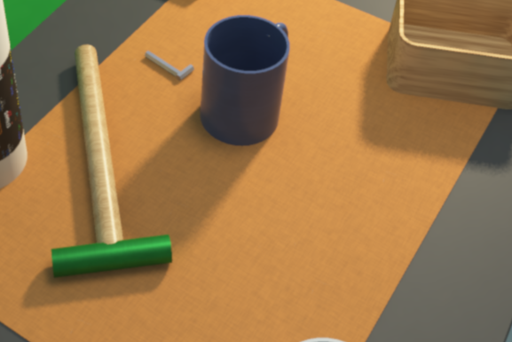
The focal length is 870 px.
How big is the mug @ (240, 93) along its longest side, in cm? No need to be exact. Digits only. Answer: 14
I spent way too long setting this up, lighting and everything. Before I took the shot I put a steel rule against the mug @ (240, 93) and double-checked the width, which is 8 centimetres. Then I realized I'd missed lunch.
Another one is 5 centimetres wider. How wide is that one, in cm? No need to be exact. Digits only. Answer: 13
